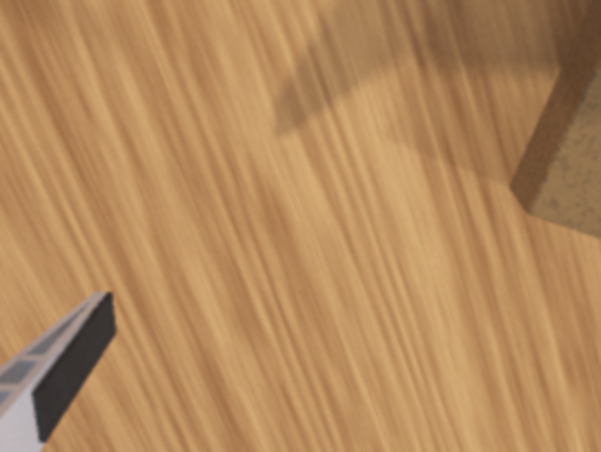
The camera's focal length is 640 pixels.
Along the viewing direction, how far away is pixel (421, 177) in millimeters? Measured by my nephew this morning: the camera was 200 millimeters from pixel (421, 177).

200

